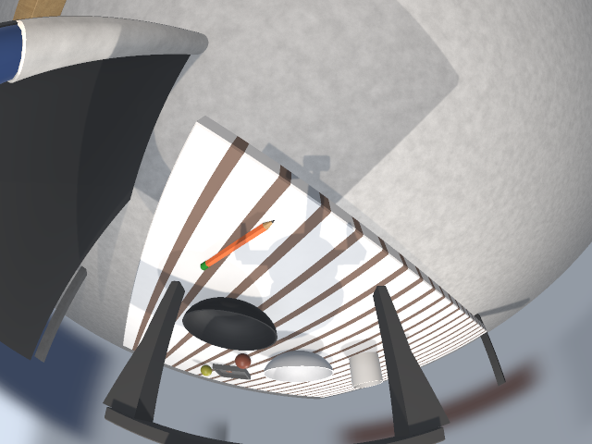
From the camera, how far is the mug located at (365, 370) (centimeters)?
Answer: 50.6
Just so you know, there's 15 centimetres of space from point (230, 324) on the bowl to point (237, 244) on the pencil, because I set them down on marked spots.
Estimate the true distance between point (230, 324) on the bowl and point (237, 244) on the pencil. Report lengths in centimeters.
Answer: 15
